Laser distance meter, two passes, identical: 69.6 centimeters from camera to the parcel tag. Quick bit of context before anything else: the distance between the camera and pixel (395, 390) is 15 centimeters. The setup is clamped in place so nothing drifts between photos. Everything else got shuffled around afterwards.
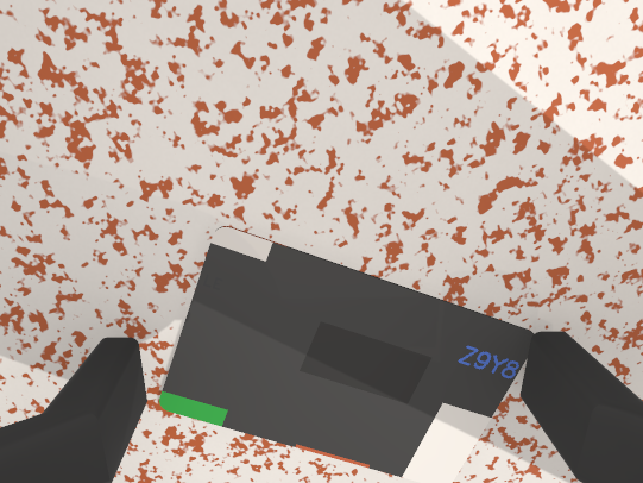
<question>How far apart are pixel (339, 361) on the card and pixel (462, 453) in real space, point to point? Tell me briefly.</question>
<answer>It comes to 5.4 centimeters.</answer>
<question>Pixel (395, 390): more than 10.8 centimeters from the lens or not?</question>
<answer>yes</answer>
